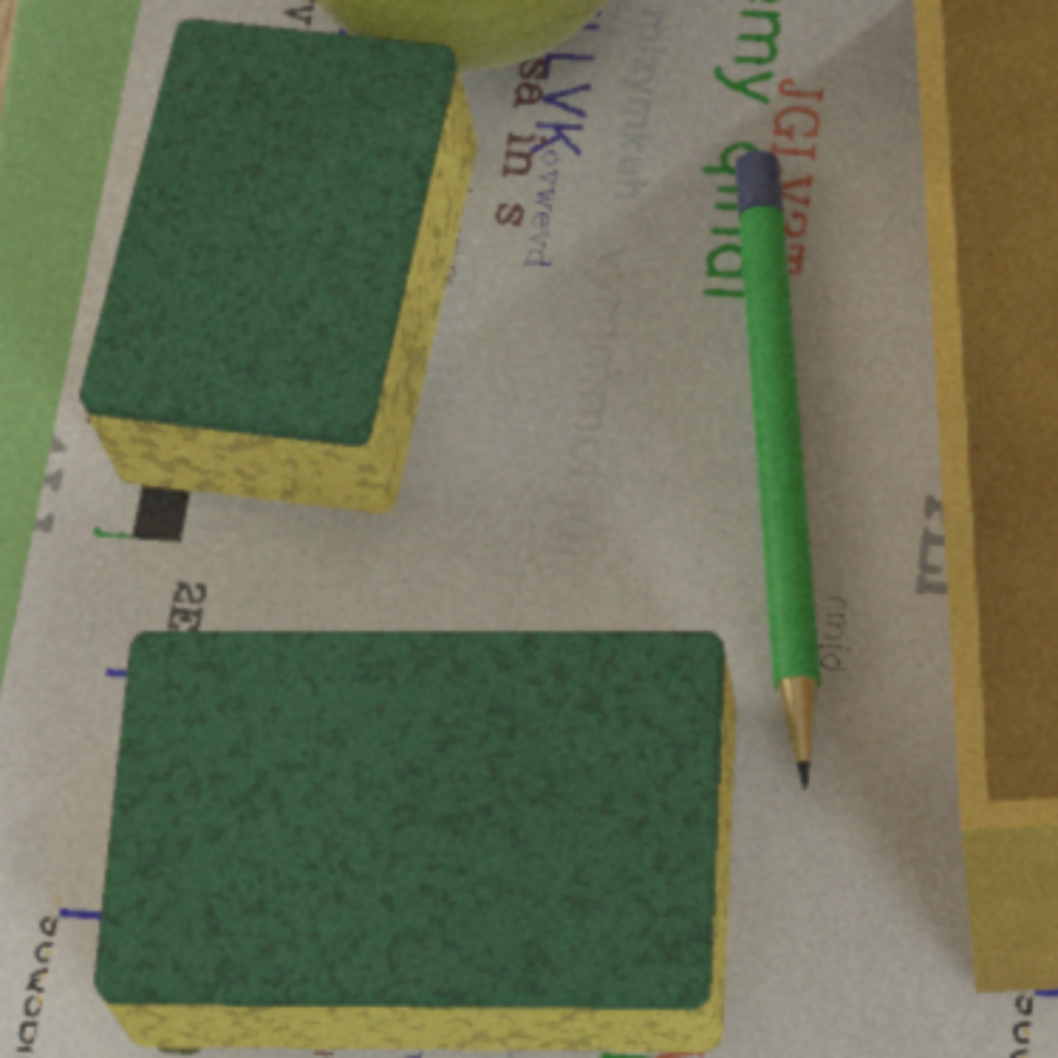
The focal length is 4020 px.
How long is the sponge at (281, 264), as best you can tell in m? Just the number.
0.096
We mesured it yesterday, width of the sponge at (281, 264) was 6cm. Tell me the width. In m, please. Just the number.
0.06
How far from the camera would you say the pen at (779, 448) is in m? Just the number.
0.745
